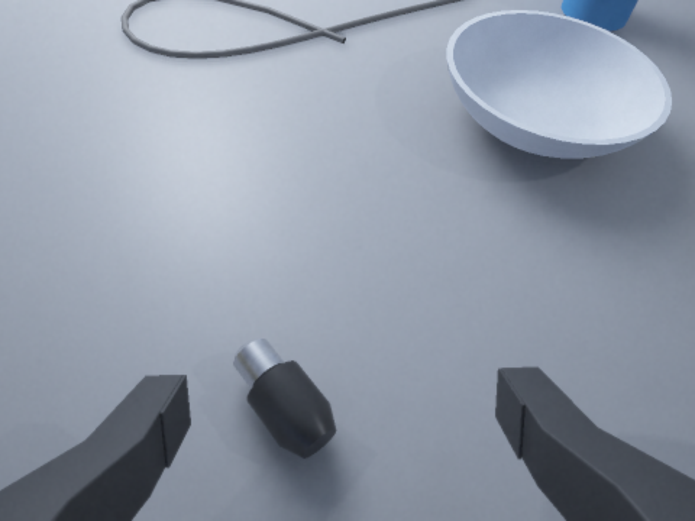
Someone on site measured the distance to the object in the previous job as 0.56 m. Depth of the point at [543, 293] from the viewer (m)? 0.201 m
